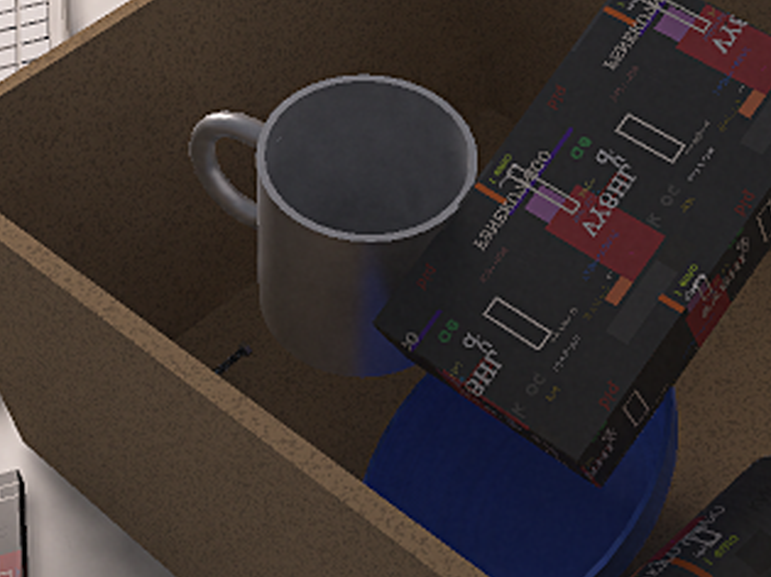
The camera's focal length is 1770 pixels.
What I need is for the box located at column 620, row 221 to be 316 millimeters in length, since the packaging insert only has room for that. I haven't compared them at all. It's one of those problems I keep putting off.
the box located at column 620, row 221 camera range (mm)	617
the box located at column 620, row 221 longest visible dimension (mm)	166
